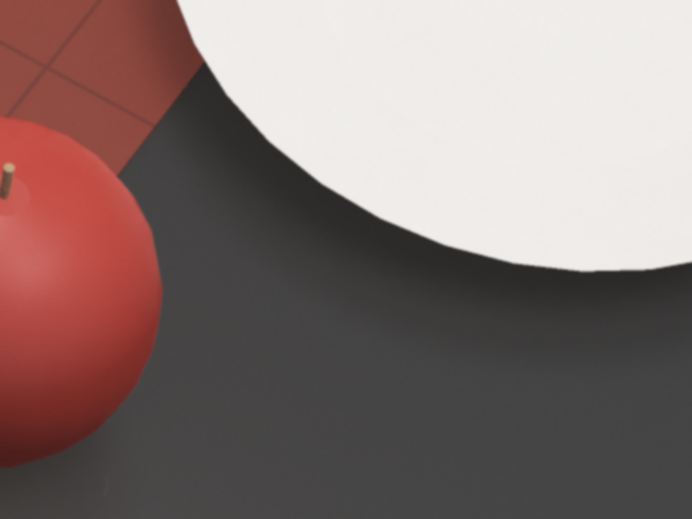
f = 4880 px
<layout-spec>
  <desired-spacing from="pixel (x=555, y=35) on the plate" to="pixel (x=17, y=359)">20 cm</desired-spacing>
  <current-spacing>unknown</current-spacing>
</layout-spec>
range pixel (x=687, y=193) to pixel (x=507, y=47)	6.4 cm
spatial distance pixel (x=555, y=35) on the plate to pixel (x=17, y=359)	21.6 cm
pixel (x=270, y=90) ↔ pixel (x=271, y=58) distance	1.2 cm
